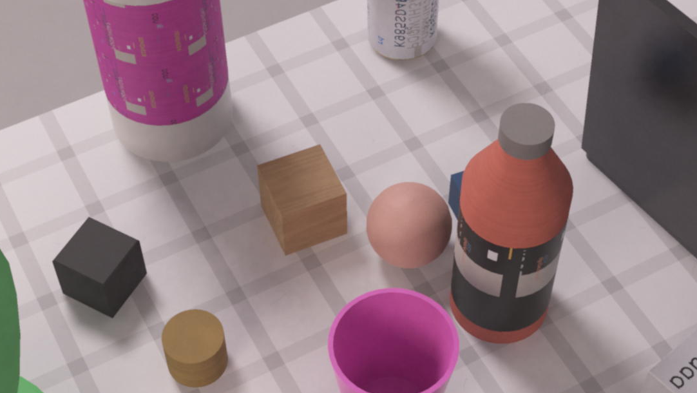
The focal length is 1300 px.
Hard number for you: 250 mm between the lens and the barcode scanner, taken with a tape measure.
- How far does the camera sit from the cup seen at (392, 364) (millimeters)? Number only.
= 805
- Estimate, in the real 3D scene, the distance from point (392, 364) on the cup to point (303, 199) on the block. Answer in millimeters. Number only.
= 123
